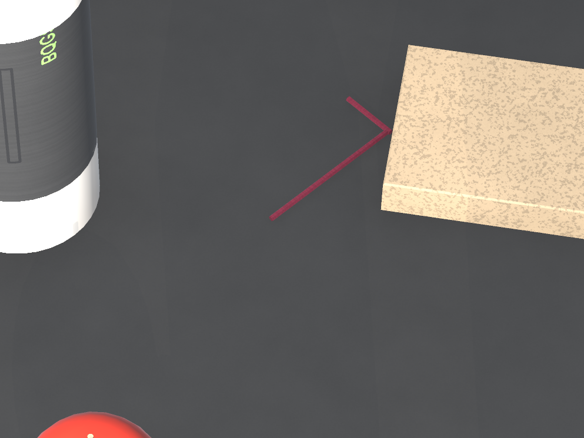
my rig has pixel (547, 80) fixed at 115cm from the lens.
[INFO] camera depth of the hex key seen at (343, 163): 114cm
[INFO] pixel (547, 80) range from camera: 115cm
